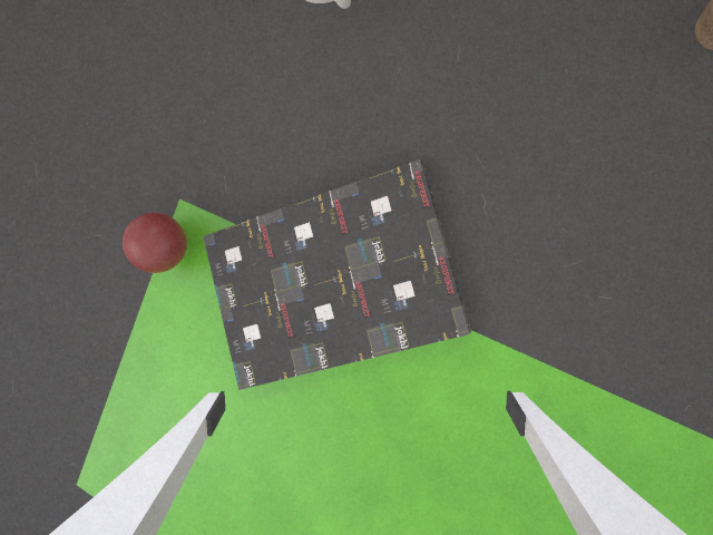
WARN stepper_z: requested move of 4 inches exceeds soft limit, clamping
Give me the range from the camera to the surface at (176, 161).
19.7 inches
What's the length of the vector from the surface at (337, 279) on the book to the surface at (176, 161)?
8.1 inches
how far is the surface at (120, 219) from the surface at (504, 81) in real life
15 inches
